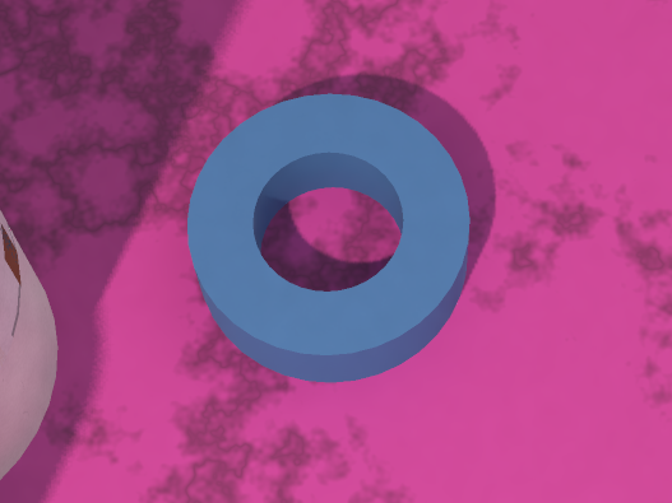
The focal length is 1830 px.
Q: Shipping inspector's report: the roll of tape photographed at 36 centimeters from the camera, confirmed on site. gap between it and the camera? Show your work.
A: Depth = 36.0 cm (your figure)
Answer: 36.0 cm
